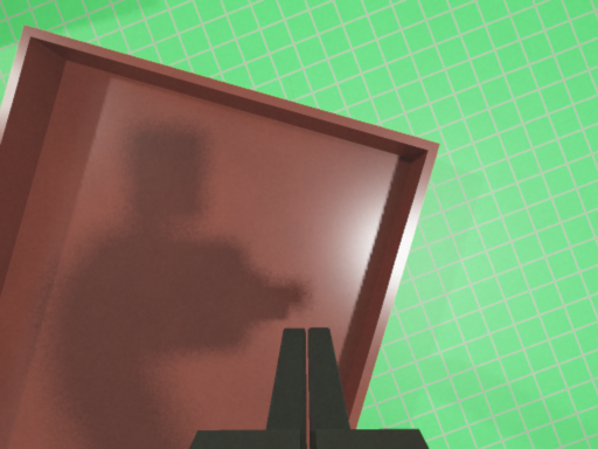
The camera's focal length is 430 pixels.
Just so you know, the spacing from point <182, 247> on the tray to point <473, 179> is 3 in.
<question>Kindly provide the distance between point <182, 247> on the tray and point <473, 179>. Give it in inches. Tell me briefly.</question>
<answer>Straight-line distance, point <182, 247> on the tray to point <473, 179>: 3 in.</answer>
